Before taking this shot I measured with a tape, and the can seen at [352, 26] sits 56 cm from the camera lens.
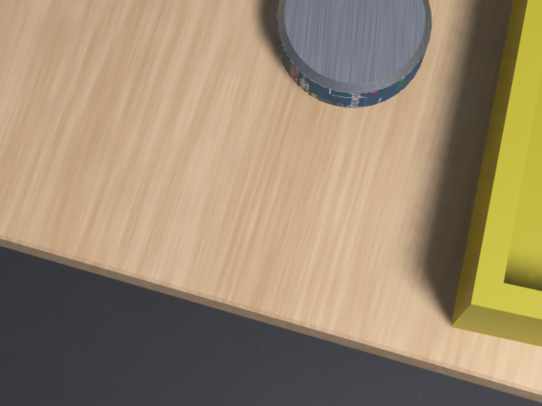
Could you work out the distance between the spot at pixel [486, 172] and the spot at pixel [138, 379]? 59.4 cm
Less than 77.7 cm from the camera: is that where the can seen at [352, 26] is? yes
